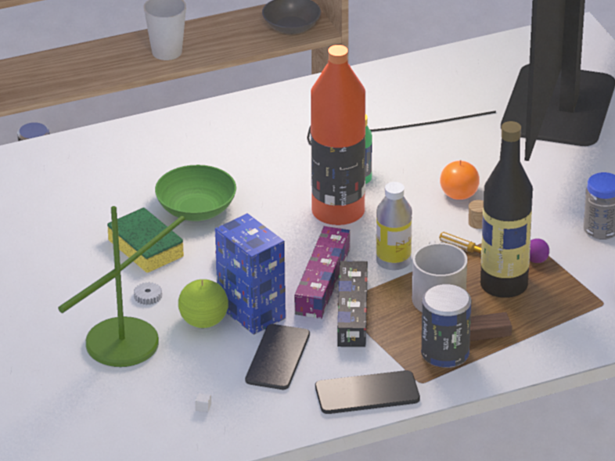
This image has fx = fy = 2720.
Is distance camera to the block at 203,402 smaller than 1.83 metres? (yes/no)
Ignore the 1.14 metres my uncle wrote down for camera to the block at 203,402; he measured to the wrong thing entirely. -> no
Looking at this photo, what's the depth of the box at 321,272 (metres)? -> 4.26 metres from the camera.
